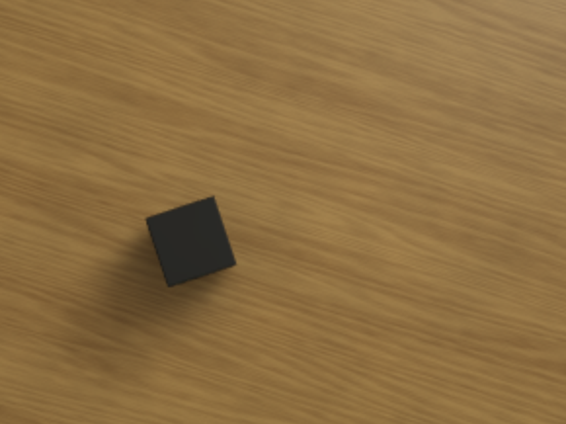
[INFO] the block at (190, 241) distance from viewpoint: 34.4 cm
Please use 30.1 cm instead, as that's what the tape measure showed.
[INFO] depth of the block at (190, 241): 30.1 cm
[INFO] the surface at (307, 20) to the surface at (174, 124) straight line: 9.6 cm
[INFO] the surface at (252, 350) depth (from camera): 33.4 cm
